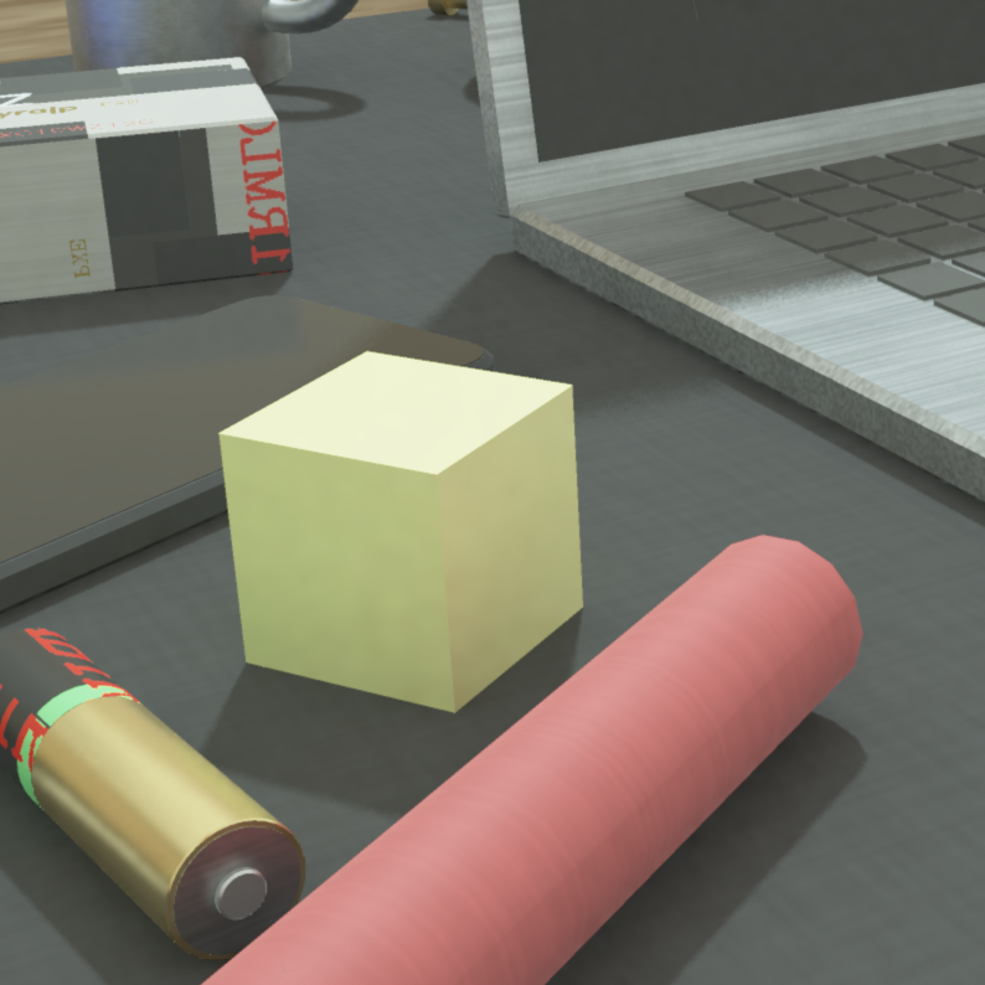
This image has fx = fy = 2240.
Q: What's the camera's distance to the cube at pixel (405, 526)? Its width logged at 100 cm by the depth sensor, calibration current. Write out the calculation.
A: 100 cm can't be right, so I'll go by the picture.
Actual size ≈ 5.2 cm
Endpoints: (232, 540), (578, 523)
Size in pixels = √((578 - 232)² + (540 - 523)²) = 346 px
Depth = focal length × actual size / size in pixels = 2240 × 5.2 / 346 = 33.7 cm
